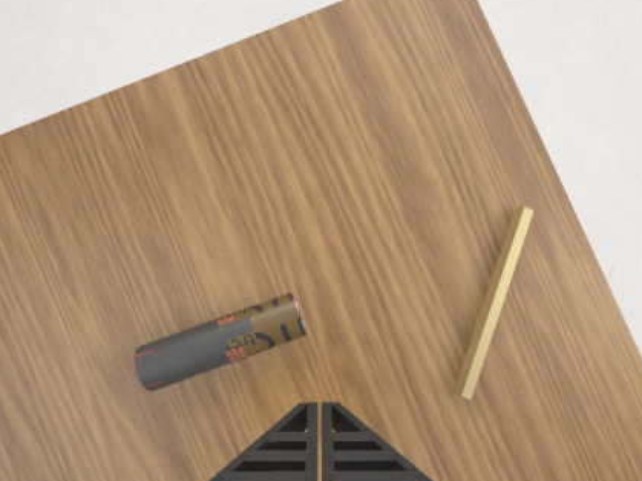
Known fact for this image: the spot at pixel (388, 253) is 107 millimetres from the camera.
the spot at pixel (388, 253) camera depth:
107 millimetres.
